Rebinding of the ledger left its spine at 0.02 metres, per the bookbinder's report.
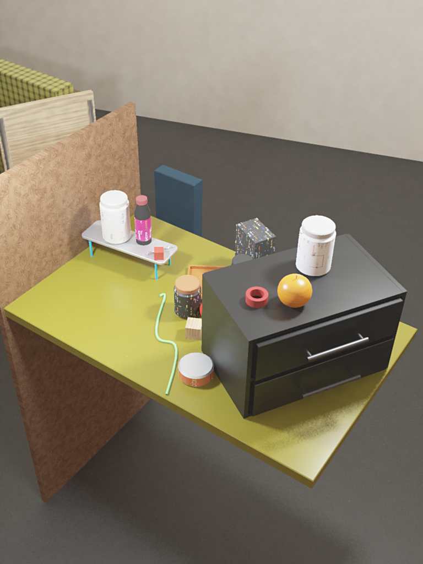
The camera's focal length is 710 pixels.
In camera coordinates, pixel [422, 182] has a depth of 4.1 metres.
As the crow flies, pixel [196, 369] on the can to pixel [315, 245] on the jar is 0.41 metres.
